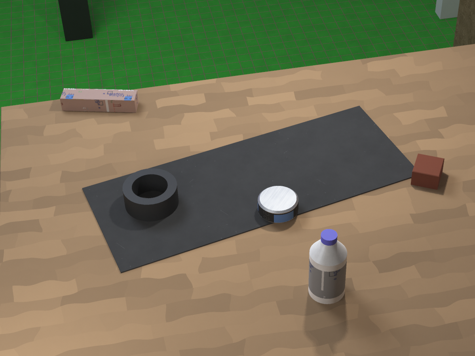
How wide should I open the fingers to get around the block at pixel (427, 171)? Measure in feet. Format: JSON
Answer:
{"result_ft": 0.2}
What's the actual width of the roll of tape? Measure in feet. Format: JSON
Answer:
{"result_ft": 0.4}
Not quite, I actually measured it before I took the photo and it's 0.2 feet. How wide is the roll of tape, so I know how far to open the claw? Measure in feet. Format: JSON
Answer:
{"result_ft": 0.2}
